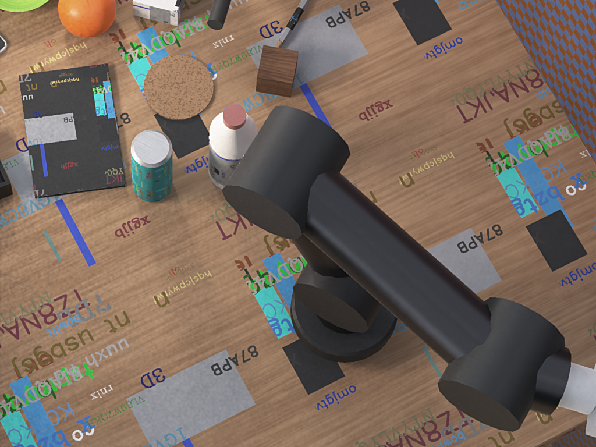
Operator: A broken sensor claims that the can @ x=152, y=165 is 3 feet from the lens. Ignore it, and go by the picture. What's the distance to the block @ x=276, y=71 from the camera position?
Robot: 10.2 feet
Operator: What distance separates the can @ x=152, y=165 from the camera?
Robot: 9.7 feet
